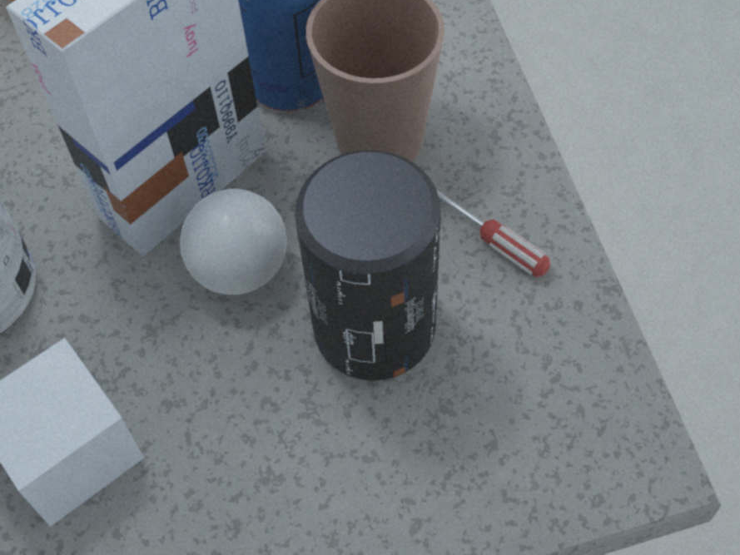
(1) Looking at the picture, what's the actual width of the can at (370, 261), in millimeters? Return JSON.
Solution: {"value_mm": 62}
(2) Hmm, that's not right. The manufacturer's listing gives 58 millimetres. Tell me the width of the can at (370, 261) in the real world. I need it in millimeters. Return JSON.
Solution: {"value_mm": 58}
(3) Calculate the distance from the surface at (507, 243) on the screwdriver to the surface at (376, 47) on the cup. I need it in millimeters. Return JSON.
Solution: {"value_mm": 129}
